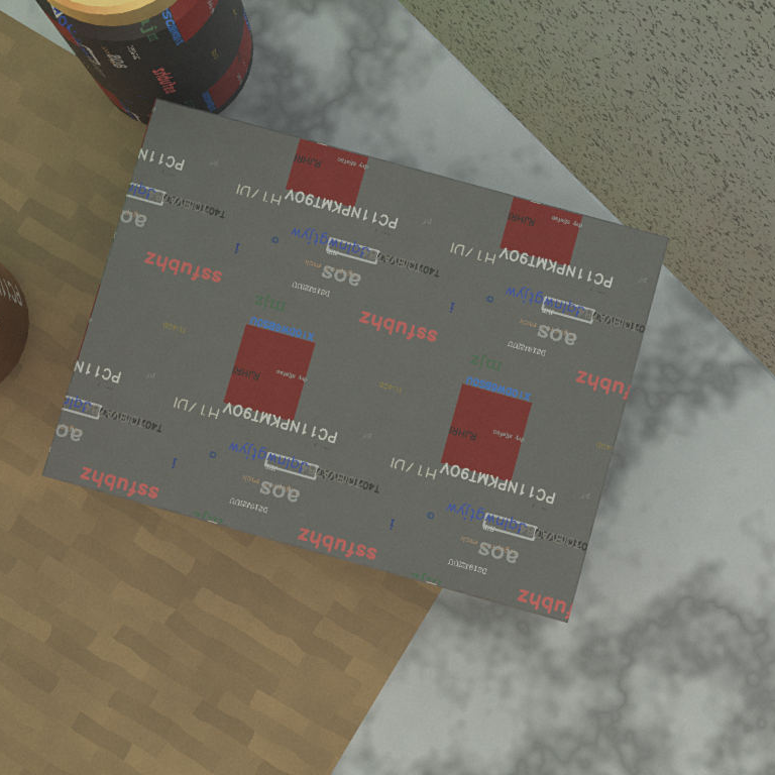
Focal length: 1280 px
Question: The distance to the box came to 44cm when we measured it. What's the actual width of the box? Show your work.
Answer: Distance from the camera ~ 44.0 cm, as given
Opposite edges: (99, 286), (618, 430)
Size in pixels = sqrt((618 - 99)**2 + (430 - 286)**2) = 539 px
Physical size = distance from the camera * size in pixels / focal length = 44.0 * 539 / 1280 = 18.5 cm
